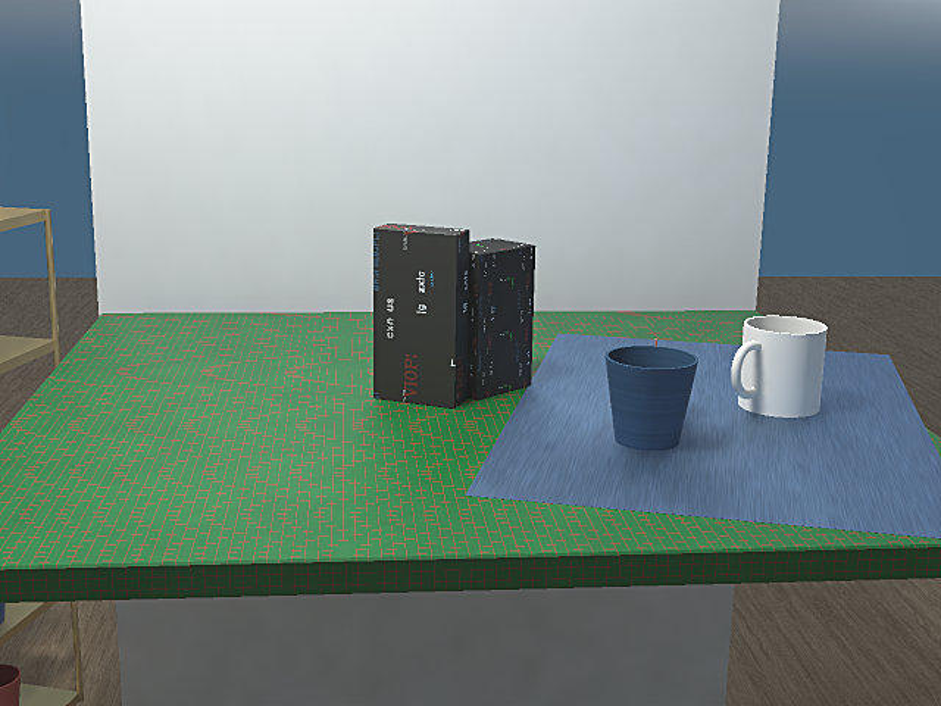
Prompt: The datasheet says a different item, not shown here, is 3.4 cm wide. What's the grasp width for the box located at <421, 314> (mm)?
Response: 101 millimeters.

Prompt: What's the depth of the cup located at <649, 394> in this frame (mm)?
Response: 1167 millimeters.

